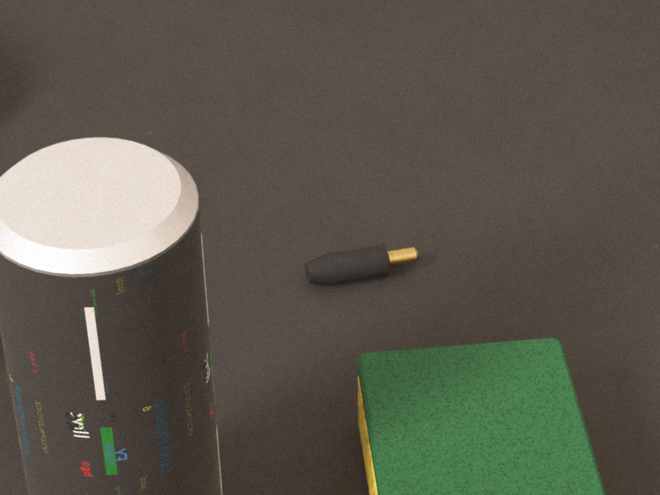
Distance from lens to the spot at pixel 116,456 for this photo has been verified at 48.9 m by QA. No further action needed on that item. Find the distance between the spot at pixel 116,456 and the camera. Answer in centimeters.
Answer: Roughly 48.9 centimetres. The 48.9 m figure must have the wrong number or unit.
